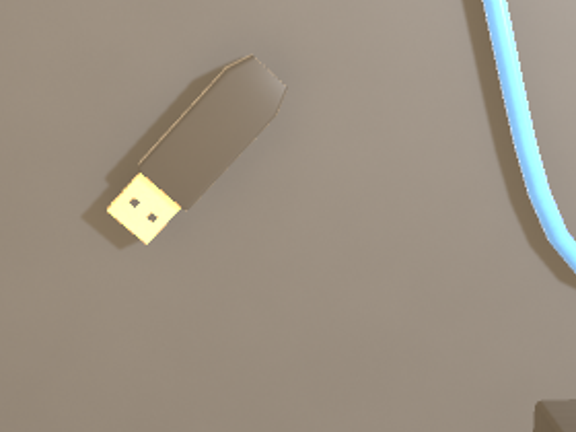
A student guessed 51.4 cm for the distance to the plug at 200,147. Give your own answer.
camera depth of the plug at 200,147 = 18.4 cm
